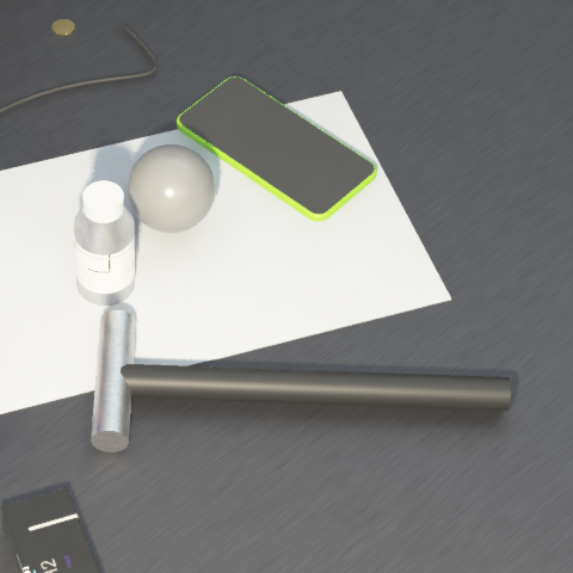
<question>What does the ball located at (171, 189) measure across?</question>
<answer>7 centimeters wide.</answer>
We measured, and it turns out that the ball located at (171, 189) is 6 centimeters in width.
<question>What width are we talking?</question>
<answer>6 centimeters wide.</answer>
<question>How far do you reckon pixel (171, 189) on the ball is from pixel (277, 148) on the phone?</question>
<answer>I get 12 centimeters.</answer>
